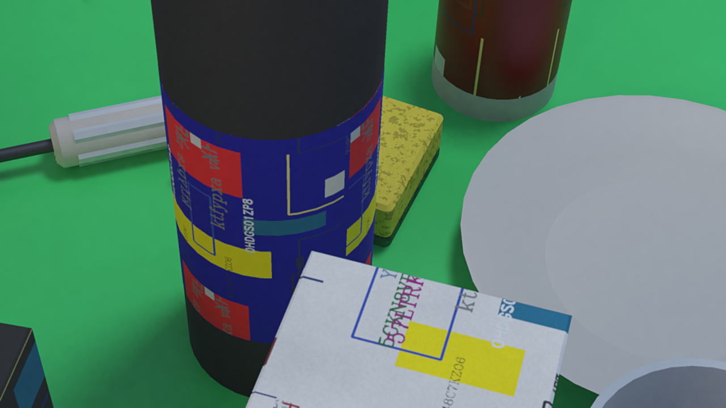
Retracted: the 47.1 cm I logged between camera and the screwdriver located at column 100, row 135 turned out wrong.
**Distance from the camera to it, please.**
57.6 cm

